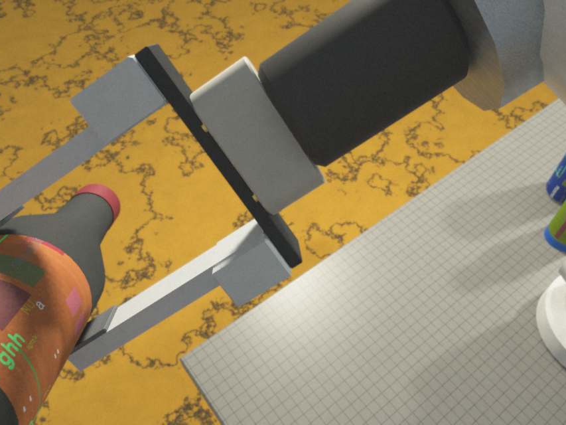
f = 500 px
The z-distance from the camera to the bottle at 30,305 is 0.178 m.
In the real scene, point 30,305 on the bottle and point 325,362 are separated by 0.449 m, point to point.
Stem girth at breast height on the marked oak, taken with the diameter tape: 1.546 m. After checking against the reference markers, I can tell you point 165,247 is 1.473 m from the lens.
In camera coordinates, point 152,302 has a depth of 0.216 m.
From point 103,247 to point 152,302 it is 1.347 m.
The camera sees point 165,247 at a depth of 1.473 m.
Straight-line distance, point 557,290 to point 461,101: 1.402 m.
